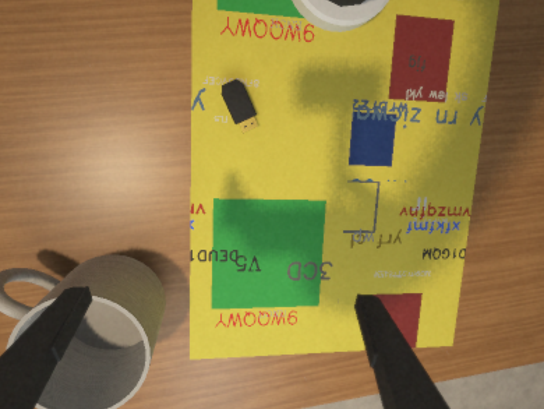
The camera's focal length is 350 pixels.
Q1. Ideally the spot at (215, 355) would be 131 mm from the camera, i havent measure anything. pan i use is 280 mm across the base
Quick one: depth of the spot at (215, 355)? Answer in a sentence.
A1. Measured from the camera, the spot at (215, 355) is 336 mm away.

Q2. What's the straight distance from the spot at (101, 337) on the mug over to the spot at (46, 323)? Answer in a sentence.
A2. The straight-line distance between the spot at (101, 337) on the mug and the spot at (46, 323) is 245 mm.

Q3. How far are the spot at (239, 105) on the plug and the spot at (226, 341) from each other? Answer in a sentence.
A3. The direct distance between the spot at (239, 105) on the plug and the spot at (226, 341) works out to 217 mm.

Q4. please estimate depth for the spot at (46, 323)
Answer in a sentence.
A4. The distance between the lens and the spot at (46, 323) is 100 mm.

